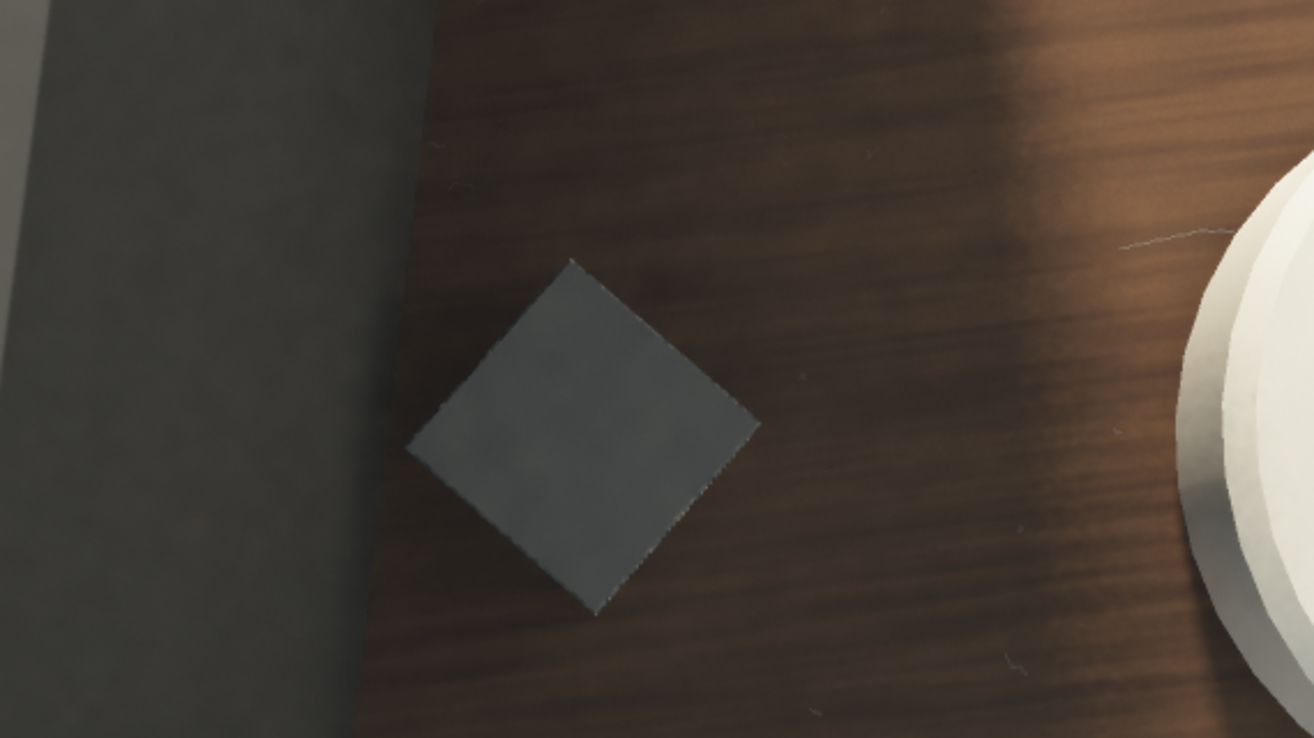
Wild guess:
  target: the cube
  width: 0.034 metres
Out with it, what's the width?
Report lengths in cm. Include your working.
Depth ≈ 31.7 cm
Opposite edges: (489, 353), (679, 520)
Size in pixels = √((679 - 489)² + (520 - 353)²) = 253 px
Focal length ≈ 2090 px
True size = depth × size in pixels / focal length = 31.7 × 253 / 2090 = 3.8 cm
